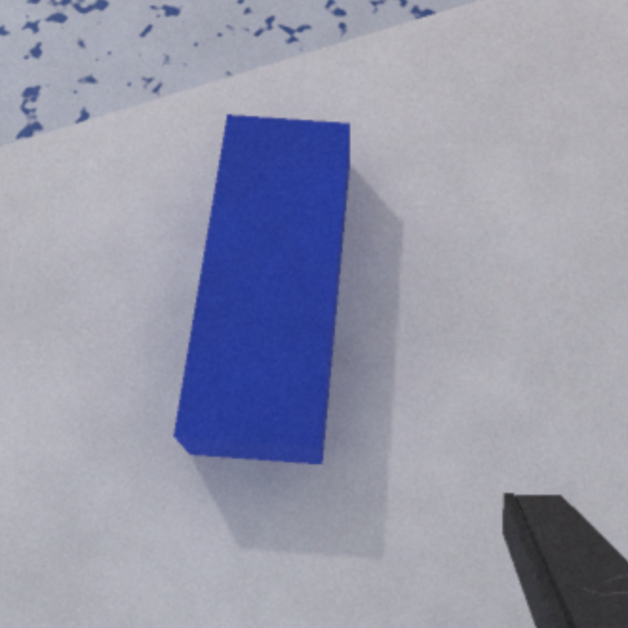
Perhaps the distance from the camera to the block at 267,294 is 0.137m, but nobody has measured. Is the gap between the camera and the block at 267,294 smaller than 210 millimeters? no
